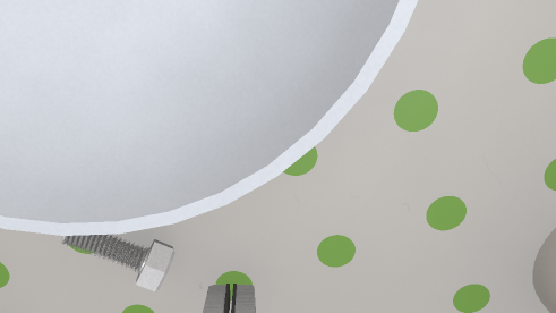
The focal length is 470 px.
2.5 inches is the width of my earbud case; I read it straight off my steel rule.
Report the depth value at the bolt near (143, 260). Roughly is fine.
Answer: 5 inches
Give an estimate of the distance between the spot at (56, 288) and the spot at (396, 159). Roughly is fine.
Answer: 4 inches
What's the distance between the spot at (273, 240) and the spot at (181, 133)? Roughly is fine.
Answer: 2 inches
